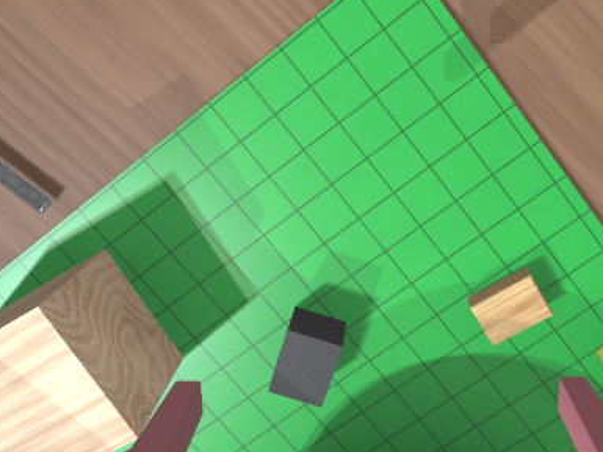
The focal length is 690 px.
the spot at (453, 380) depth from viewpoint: 32.7 cm
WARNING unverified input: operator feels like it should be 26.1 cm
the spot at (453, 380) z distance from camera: 32.7 cm
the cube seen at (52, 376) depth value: 27.4 cm
